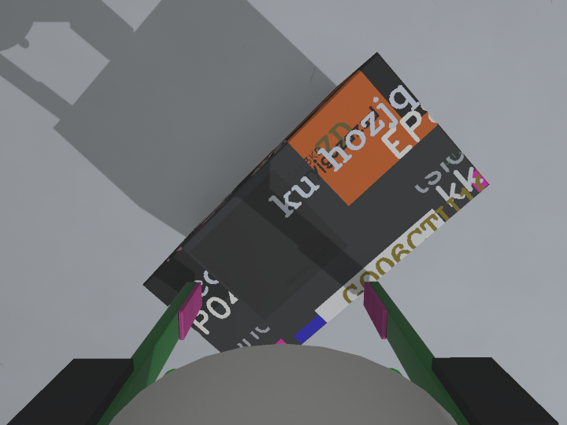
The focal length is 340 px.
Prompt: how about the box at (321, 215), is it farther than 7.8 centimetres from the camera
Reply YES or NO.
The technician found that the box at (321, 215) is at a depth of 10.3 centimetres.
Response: YES

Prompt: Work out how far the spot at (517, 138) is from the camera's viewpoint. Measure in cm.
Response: Approximately 16.9 centimetres

